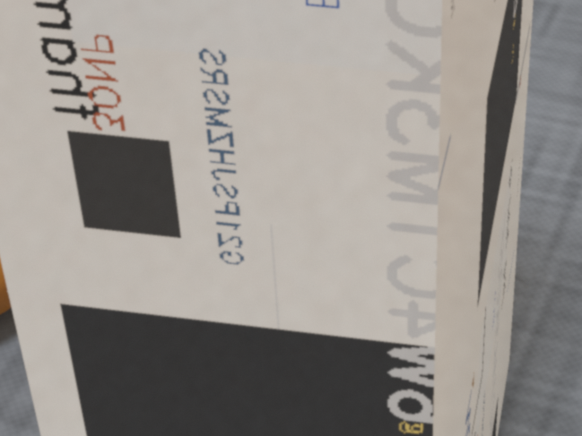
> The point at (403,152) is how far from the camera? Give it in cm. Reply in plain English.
The point at (403,152) sits 18.9 centimetres from the camera.
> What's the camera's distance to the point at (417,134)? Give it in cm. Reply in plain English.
The point at (417,134) is at a depth of 18.7 centimetres.
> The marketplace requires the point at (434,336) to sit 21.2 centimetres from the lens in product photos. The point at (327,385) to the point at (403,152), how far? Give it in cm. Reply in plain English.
The 3D distance between the point at (327,385) and the point at (403,152) comes to 4.5 centimetres.
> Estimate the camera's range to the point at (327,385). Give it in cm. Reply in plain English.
The range from the camera to the point at (327,385) is 21.9 centimetres.
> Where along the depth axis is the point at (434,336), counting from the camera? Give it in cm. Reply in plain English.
The point at (434,336) has a depth from the camera of 20.8 centimetres.
